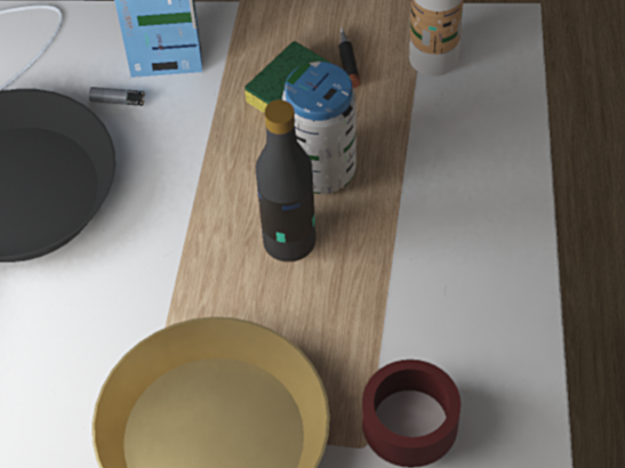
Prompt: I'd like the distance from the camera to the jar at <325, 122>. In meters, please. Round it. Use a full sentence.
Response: Relative to the camera, the jar at <325, 122> sits at a depth of 1.5 m.

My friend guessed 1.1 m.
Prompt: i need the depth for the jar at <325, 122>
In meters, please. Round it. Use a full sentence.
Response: The jar at <325, 122> is at a depth of 1.5 m.

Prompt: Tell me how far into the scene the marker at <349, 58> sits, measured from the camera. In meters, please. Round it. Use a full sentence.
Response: In camera coordinates, the marker at <349, 58> has a depth of 1.7 m.

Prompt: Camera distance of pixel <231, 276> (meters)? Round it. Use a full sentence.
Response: The camera is separated from pixel <231, 276> by 1.6 m.

